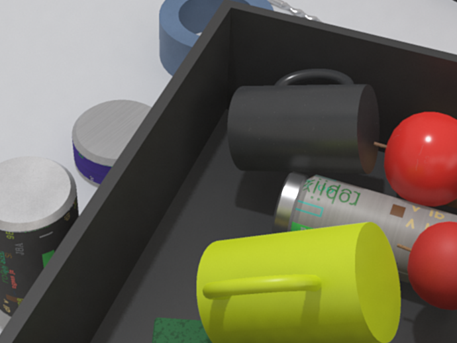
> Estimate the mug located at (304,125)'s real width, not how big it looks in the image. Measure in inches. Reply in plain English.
That'd be about 4.8 in.
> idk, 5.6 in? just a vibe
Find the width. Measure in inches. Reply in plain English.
It's about 4.8 in across.
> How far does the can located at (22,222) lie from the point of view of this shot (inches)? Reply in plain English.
Roughly 26.5 in.
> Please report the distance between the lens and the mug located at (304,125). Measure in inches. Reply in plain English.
That's 29.8 in.
